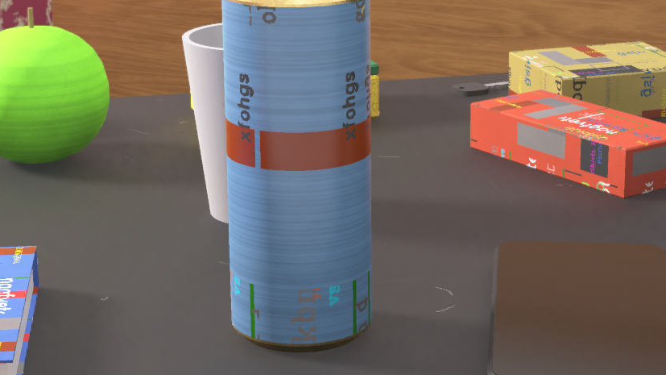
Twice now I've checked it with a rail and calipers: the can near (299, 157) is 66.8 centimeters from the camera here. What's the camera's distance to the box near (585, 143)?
91.4 centimeters.

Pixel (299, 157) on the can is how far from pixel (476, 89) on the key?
47.6 centimeters.

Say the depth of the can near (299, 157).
66.8 centimeters.

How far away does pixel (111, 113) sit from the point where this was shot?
109.1 centimeters.

